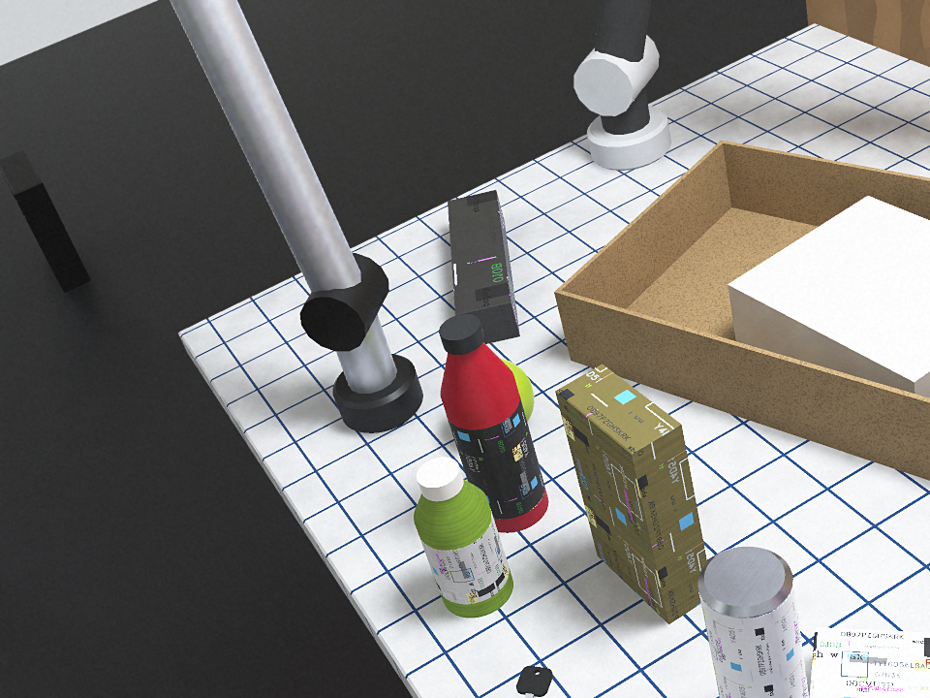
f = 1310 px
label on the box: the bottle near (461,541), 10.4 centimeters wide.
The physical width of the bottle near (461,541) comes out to 10.4 centimeters.
